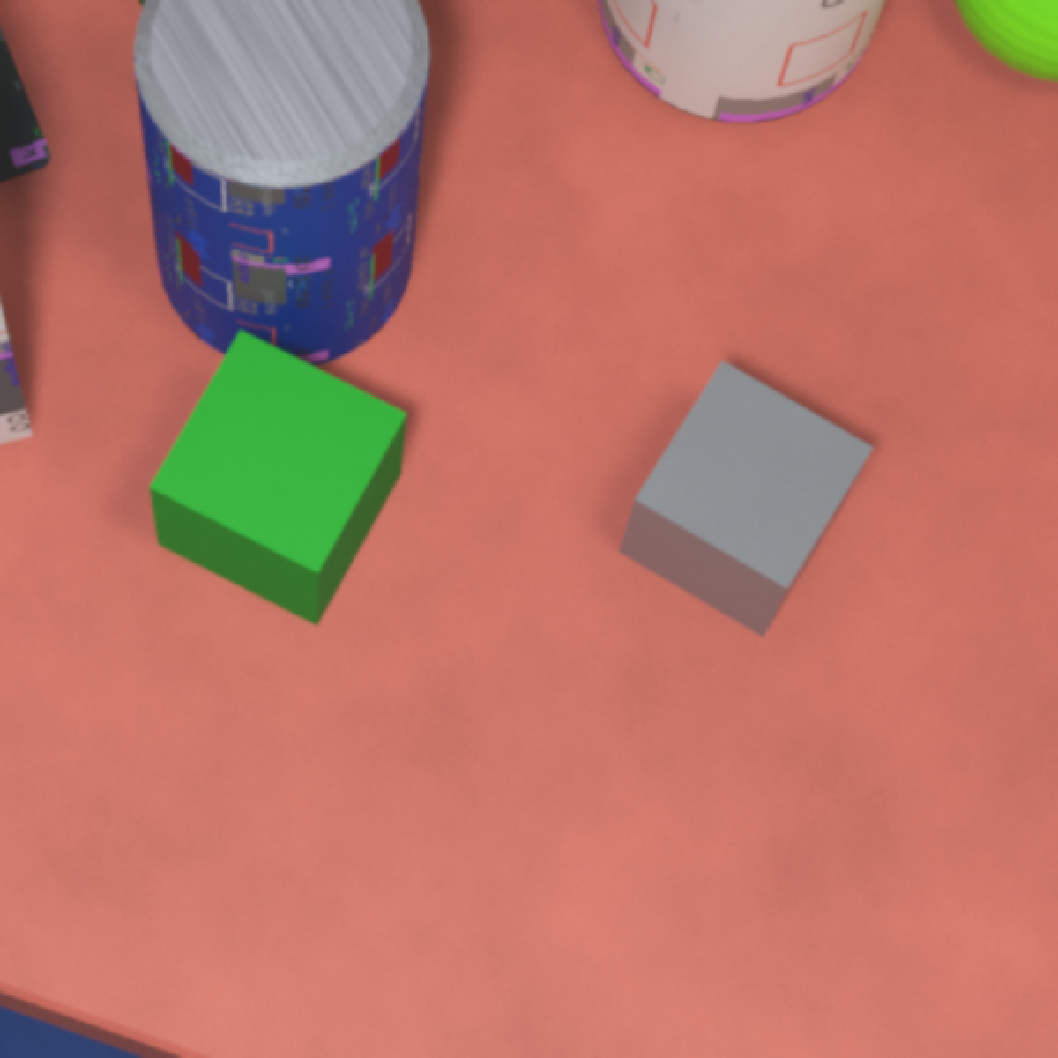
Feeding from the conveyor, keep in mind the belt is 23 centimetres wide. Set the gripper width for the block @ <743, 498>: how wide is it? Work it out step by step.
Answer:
Distance from the camera ≈ 76.3 cm
Edges: (664, 452), (819, 543)
Size in the image = √((819 − 664)² + (543 − 452)²) = 180 px
Focal length ≈ 3200 px
Physical size = distance from the camera × size in the image ÷ focal length = 76.3 × 180 ÷ 3200 = 4.3 cm
